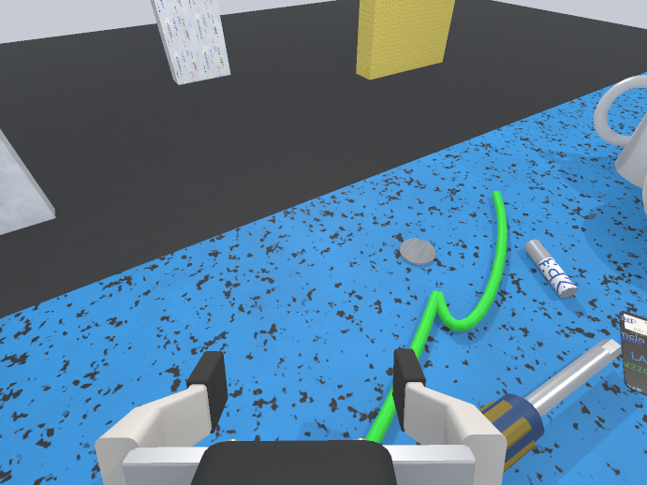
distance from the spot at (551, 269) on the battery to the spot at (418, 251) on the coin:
0.084m.
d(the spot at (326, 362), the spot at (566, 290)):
0.155m.
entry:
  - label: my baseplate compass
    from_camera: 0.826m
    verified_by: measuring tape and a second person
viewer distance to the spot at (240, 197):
1.449m.
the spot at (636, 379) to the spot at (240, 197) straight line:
1.39m.
